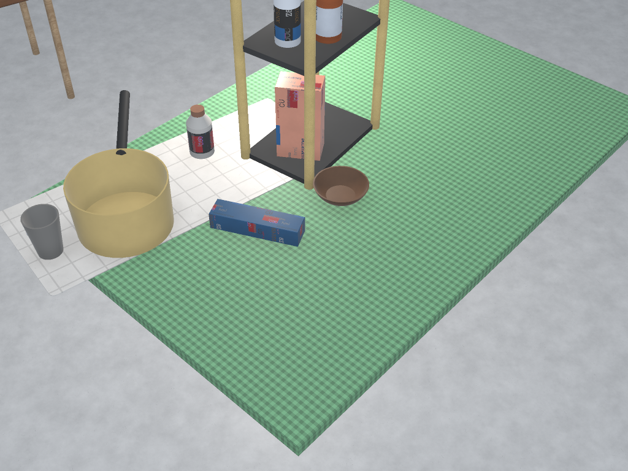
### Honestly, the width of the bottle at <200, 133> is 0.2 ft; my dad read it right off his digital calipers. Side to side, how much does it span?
0.2 ft

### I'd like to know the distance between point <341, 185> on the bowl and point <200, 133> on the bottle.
1.2 ft

